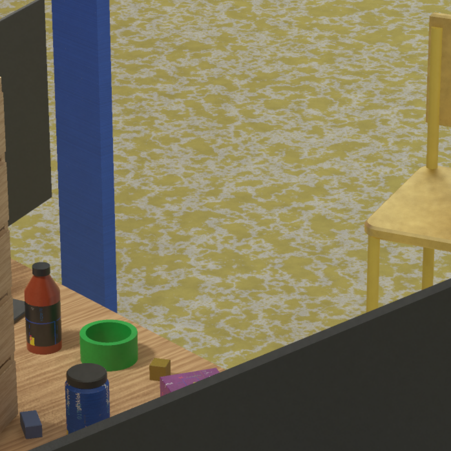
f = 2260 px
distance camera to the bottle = 373cm
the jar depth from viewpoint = 342cm
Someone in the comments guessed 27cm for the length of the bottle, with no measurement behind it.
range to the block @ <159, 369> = 366cm
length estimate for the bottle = 16cm
